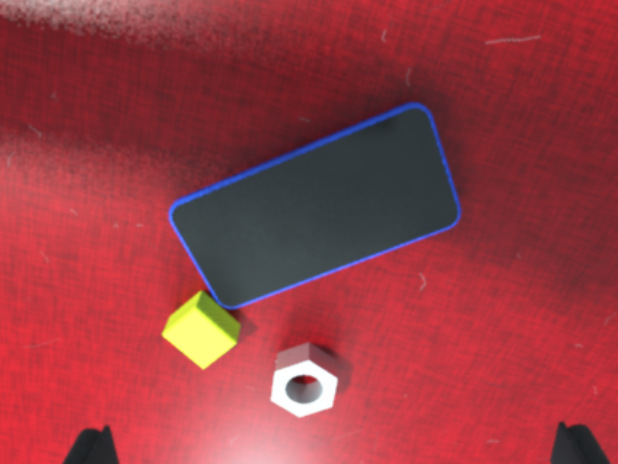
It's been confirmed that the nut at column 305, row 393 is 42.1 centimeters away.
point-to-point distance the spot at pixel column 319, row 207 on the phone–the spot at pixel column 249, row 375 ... 15.9 centimeters
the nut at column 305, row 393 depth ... 42.1 centimeters
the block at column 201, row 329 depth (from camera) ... 37.9 centimeters
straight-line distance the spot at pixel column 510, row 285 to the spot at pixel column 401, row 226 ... 10.2 centimeters
